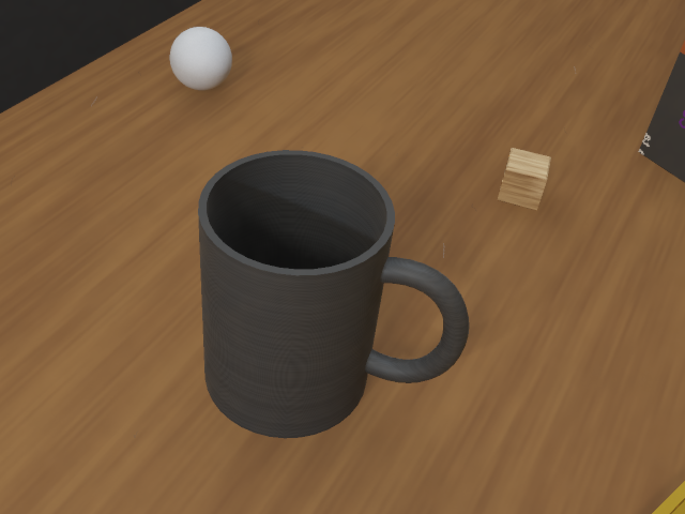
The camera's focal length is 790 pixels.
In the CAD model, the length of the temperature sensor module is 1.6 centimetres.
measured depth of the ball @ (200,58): 50 centimetres
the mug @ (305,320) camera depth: 28 centimetres
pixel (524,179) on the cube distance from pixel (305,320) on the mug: 21 centimetres
